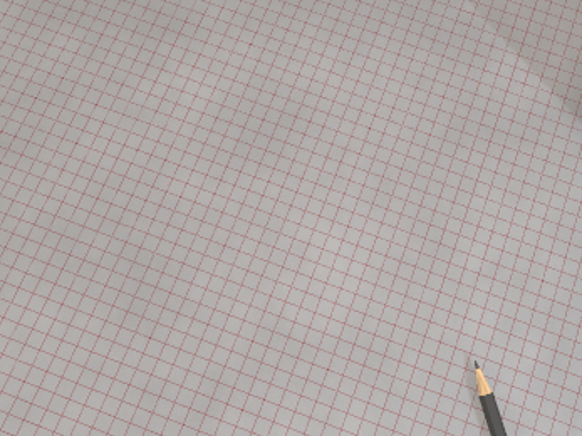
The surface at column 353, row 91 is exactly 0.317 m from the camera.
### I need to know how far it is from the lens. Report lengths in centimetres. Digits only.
31.7

